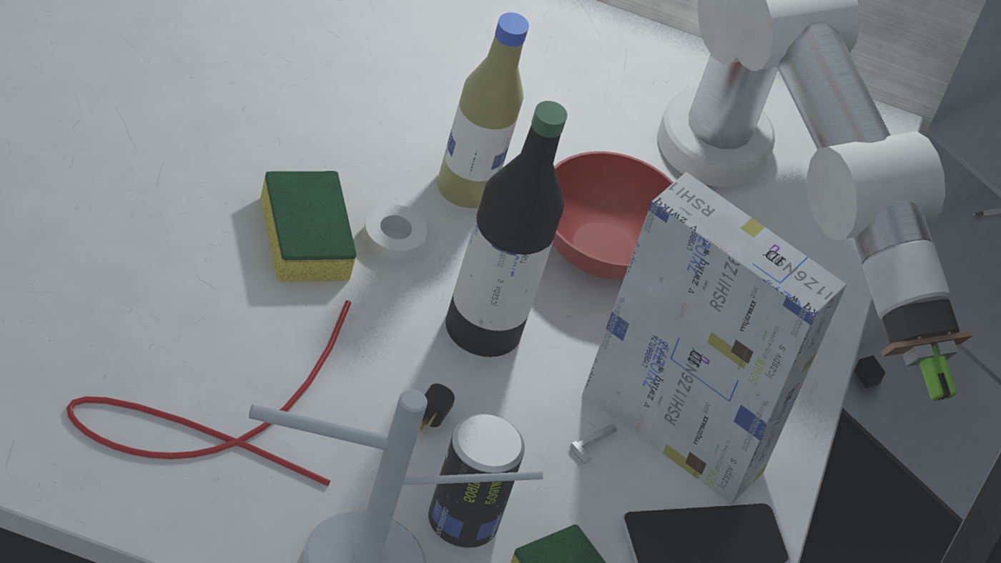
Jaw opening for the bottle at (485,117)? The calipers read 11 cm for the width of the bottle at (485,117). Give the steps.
Actual span = 11.0 cm (from the question)
Answer: 11.0 cm
